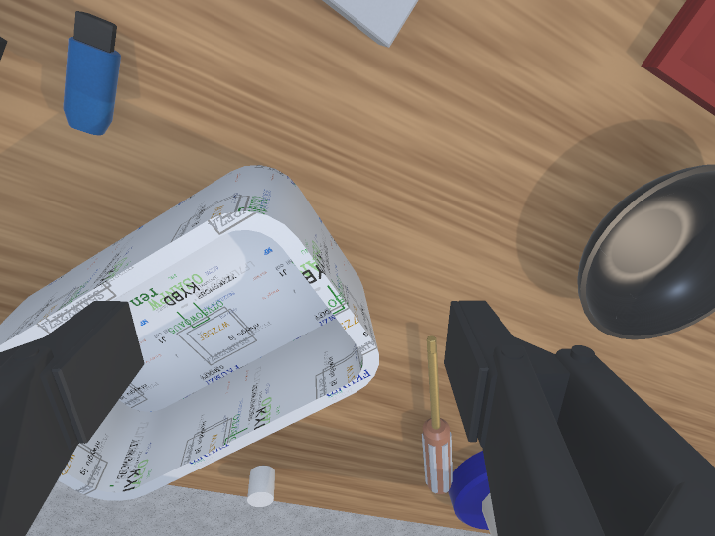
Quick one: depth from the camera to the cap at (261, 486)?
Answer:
About 29.3 cm.
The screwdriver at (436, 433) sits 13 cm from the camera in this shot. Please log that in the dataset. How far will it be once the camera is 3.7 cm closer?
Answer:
9.3 cm.
